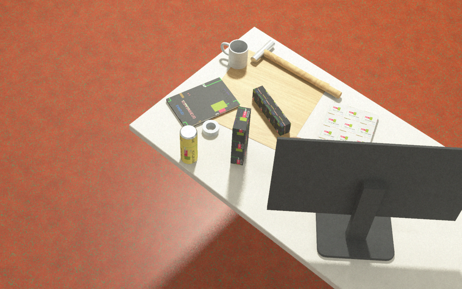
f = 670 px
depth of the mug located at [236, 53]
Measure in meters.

2.25 meters

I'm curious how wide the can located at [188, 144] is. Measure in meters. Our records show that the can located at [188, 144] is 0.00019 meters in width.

That 0.00019 meters doesn't fit this picture. I'd estimate 0.05 meters.

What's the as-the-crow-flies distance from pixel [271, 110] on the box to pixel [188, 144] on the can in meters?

0.32 meters

